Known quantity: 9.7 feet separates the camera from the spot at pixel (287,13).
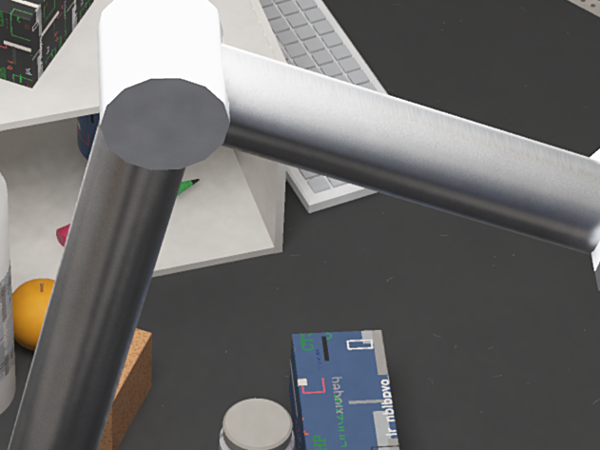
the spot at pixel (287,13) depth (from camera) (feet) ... 9.7
